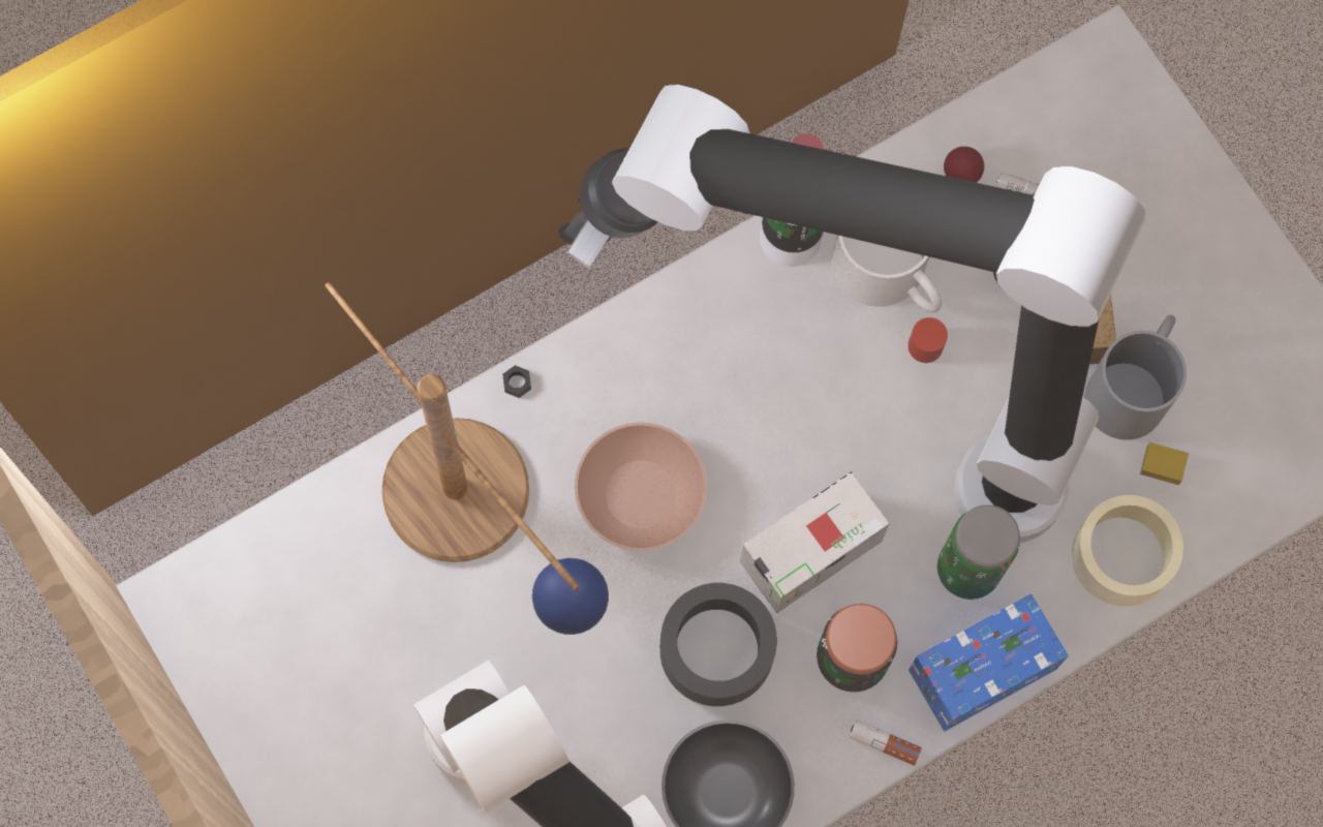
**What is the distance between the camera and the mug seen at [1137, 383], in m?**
2.51 meters.

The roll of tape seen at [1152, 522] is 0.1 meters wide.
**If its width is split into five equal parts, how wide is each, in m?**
0.02 meters.

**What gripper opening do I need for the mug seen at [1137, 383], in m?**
0.08 meters.

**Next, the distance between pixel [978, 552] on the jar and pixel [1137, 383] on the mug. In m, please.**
0.29 meters.

